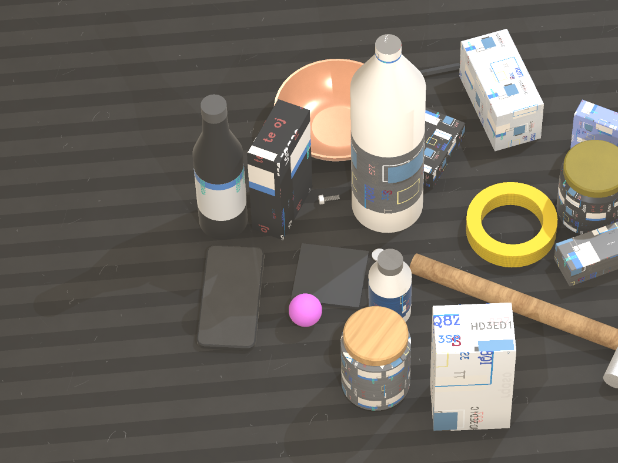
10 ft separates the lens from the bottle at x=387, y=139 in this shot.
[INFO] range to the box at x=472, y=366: 10 ft
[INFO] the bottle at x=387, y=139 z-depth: 10 ft
